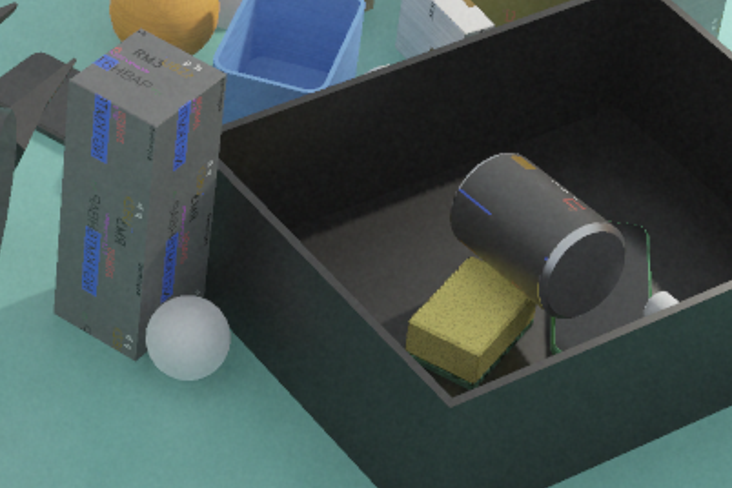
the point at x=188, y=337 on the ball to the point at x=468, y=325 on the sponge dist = 0.2 meters
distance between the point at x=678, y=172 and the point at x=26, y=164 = 0.48 meters
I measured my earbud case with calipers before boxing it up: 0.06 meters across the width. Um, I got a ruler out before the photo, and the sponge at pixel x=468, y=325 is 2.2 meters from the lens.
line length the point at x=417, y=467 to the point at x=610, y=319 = 0.24 meters
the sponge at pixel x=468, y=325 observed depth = 2.2 meters
